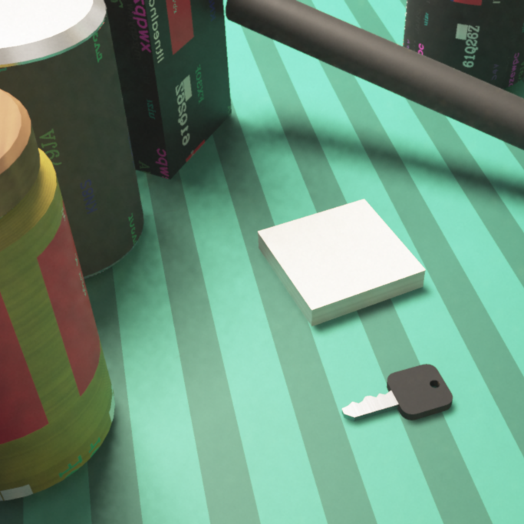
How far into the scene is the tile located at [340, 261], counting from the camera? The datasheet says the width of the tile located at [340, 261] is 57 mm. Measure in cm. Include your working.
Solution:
True span ≈ 5.7 cm (your figure)
Opposite edges: (281, 280), (398, 238)
Span in pixels = √((398 - 281)² + (280 - 238)²) = 124 px
Focal length ≈ 810 px
Distance = focal length × true span / span in pixels = 810 × 5.7 / 124 = 37.2 cm
